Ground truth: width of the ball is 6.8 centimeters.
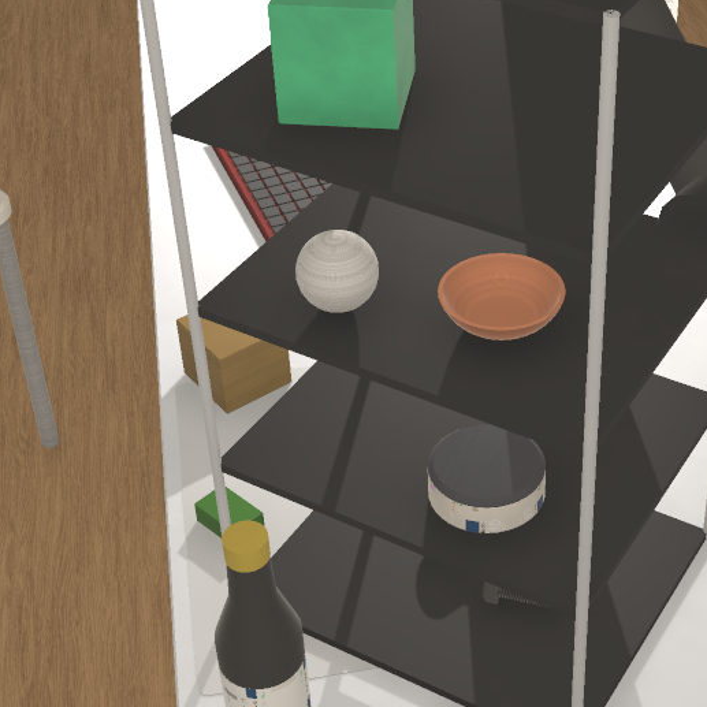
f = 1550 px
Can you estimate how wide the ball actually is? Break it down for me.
True span = 6.8 cm (as stated)
So the width is 6.8 cm.
